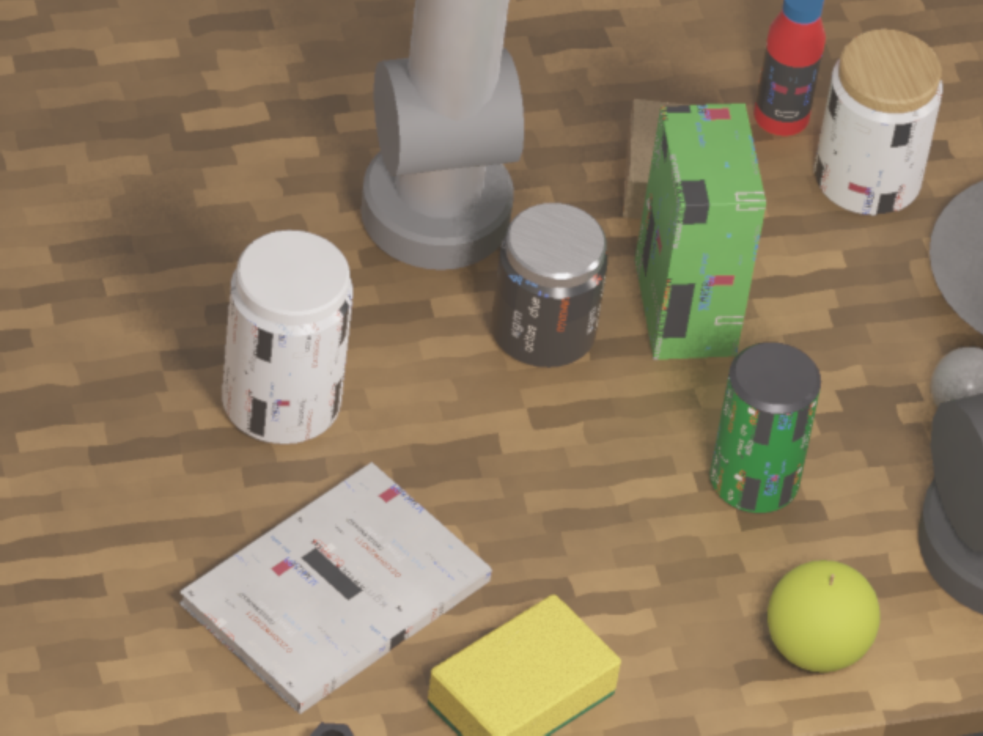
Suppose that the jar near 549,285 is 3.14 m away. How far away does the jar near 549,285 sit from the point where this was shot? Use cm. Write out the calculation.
Distance = 314.0 cm (given)
No estimate is needed, so the answer is 314.0 cm.
